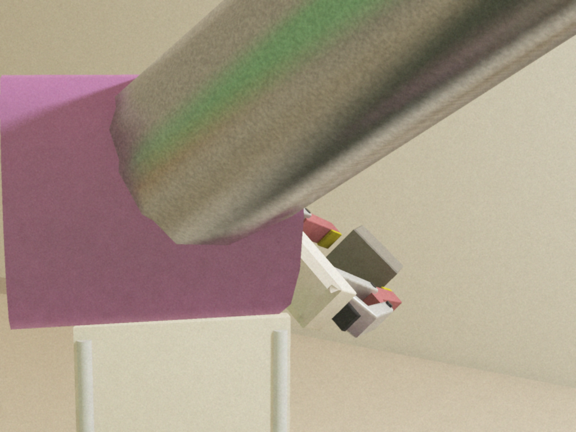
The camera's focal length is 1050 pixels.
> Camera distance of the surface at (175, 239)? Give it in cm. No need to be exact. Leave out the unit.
39
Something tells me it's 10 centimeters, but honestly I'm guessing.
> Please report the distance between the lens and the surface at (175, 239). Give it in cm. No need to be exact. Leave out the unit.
39
